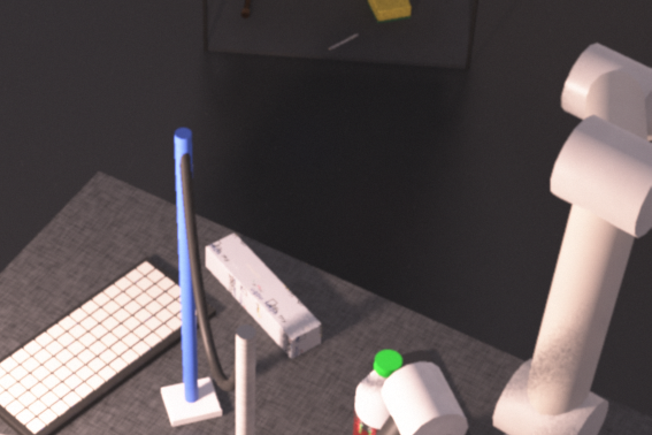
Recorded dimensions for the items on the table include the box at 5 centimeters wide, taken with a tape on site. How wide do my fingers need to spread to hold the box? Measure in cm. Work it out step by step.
Real size = 5.0 cm (as stated)
No estimate is needed, so the answer is 5.0 cm.
